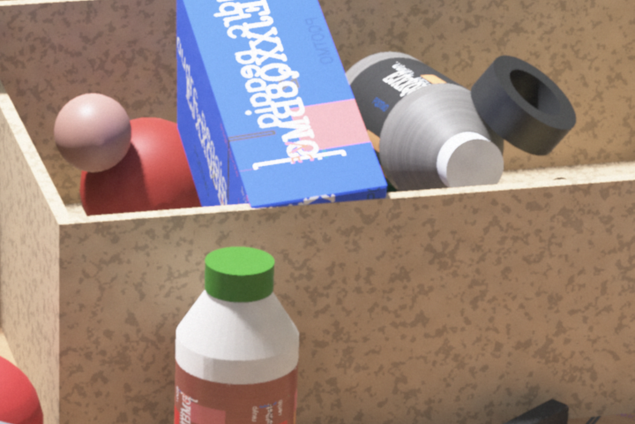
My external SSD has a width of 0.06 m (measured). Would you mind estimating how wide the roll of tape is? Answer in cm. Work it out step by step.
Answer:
Depth ≈ 143.8 cm
Endpoints: (484, 71), (561, 139)
Span in the image = sqrt((561 - 484)^2 + (139 - 71)^2) = 103 px
Focal length ≈ 2890 px
Actual span = depth * span in the image / focal length = 143.8 * 103 / 2890 = 5.1 cm
